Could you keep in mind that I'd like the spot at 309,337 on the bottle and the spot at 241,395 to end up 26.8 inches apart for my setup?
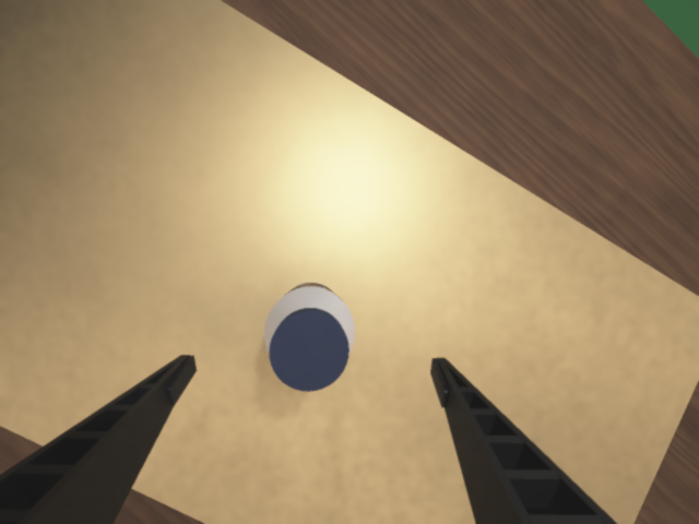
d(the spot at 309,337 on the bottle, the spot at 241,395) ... 6 inches
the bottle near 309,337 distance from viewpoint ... 5 inches
